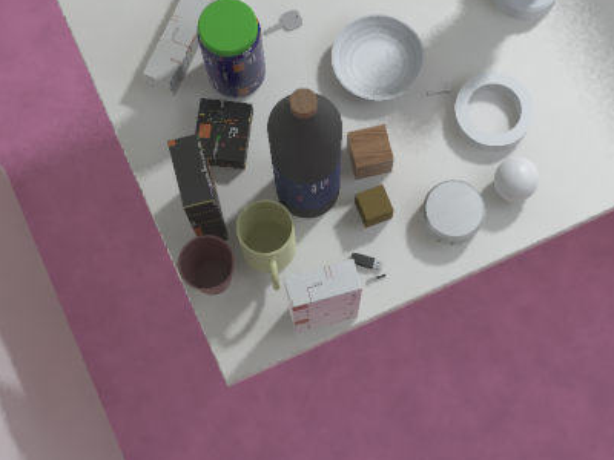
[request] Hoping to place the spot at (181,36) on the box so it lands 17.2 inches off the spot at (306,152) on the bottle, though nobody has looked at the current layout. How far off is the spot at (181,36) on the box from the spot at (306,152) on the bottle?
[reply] 14.5 inches
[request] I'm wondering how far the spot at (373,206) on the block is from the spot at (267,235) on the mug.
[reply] 5.9 inches
